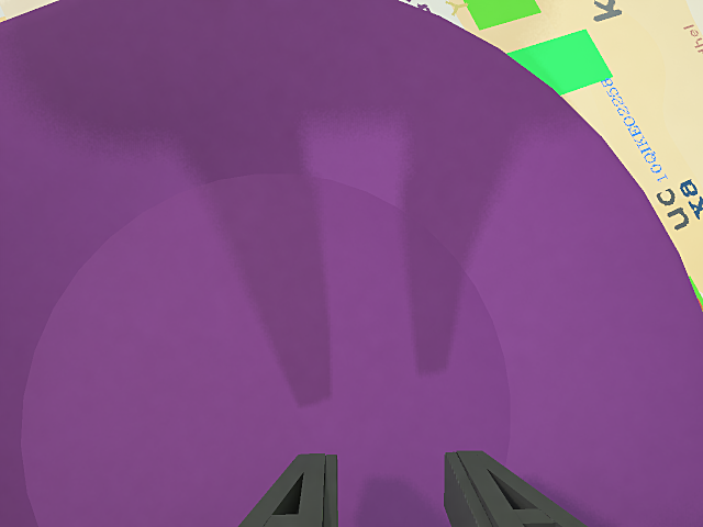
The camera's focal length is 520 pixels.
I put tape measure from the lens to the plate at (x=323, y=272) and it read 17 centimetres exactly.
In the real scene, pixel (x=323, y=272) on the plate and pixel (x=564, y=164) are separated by 8.7 centimetres, point to point.
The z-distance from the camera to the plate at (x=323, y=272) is 17 centimetres.
